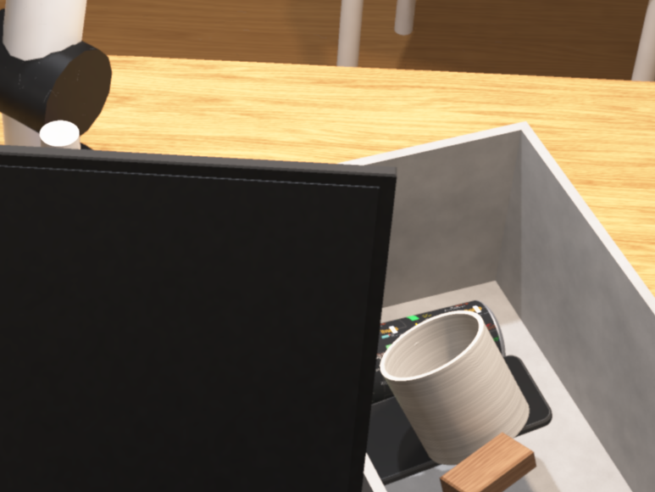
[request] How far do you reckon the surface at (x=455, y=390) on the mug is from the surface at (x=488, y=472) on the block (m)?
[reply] 0.06 m
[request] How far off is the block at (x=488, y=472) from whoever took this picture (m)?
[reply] 1.25 m
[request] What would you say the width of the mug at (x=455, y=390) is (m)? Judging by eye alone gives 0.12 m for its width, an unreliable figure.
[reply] 0.08 m
